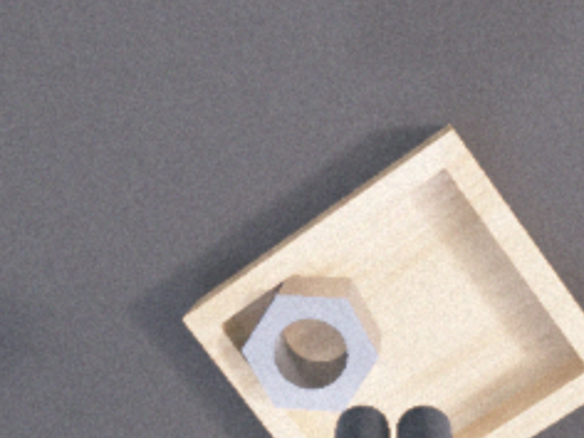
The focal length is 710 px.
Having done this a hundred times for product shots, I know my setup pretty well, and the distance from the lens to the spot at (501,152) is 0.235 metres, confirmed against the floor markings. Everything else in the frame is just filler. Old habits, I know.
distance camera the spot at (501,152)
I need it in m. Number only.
0.235
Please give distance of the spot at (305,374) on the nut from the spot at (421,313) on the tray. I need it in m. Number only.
0.045
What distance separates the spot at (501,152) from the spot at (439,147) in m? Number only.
0.028
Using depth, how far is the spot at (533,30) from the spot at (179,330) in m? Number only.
0.163
